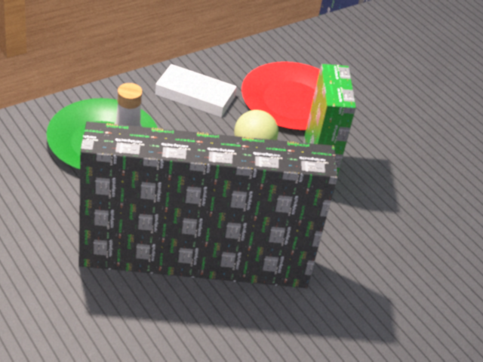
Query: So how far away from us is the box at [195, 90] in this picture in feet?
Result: The camera sees the box at [195, 90] at a depth of 5.1 feet.
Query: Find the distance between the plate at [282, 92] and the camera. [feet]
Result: The range from the camera to the plate at [282, 92] is 5.2 feet.
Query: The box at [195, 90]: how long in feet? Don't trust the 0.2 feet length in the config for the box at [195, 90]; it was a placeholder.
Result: The overall length of the box at [195, 90] works out to 0.4 feet.
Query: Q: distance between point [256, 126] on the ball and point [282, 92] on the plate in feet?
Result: Taking depth into account, point [256, 126] on the ball and point [282, 92] on the plate are 0.6 feet apart.
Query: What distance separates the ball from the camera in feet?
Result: The depth of the ball is 4.7 feet.
